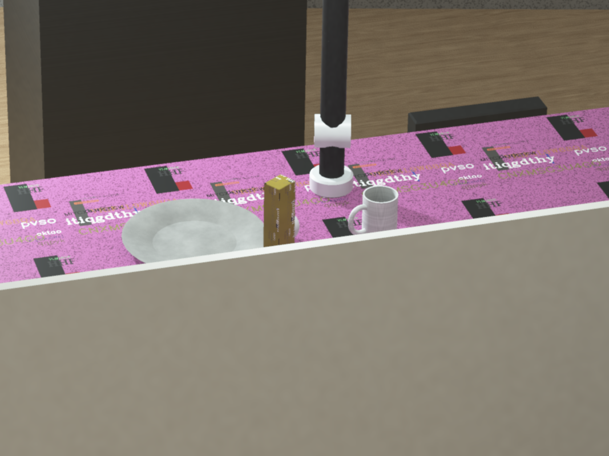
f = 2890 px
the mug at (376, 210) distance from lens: 529 centimetres.
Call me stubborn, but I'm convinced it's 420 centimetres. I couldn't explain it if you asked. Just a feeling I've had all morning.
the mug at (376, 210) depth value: 529 centimetres.
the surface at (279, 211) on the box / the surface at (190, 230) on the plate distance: 26 centimetres.
